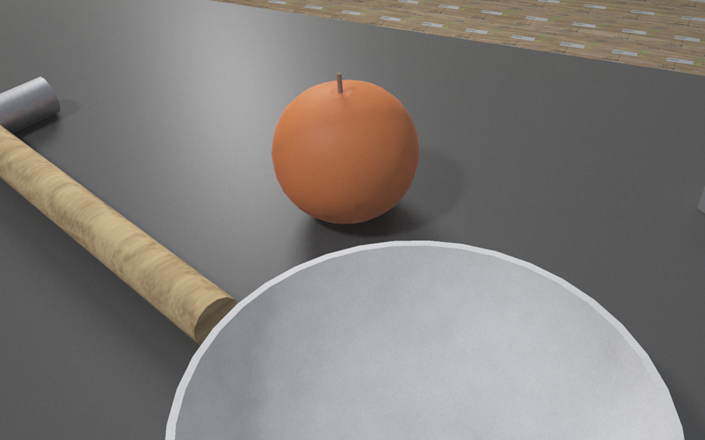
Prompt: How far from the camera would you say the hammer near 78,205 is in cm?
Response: approx. 35.5 centimeters

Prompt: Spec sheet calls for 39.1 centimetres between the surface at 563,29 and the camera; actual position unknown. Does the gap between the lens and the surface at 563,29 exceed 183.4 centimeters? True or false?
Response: true

